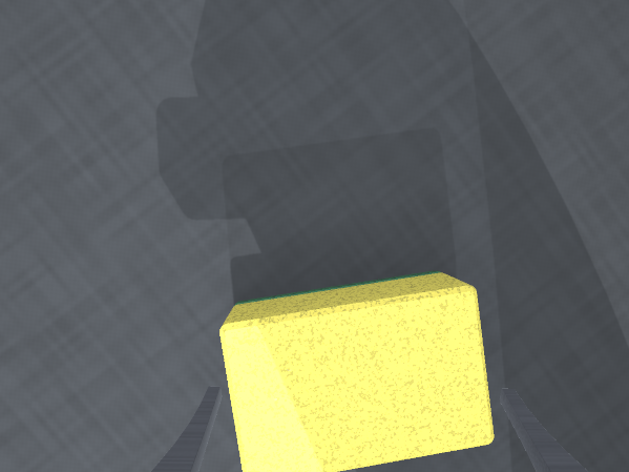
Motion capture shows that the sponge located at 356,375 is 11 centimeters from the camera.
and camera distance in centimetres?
11 centimeters
